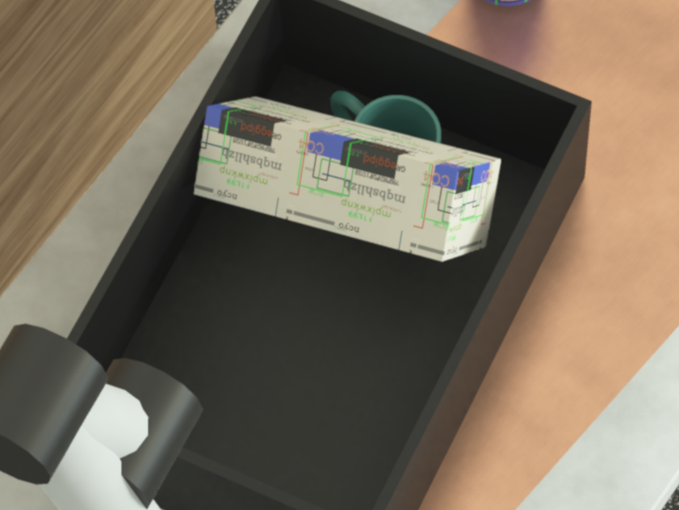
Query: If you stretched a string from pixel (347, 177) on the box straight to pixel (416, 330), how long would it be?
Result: 0.5 ft
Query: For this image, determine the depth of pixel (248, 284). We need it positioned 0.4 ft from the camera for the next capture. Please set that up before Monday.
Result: 7.9 ft
